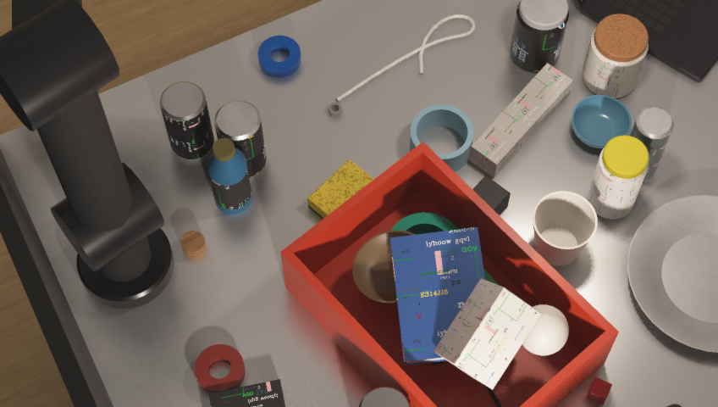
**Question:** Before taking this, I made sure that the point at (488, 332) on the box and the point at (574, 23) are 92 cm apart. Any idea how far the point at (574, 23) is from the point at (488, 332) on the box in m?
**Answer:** 0.92 meters.

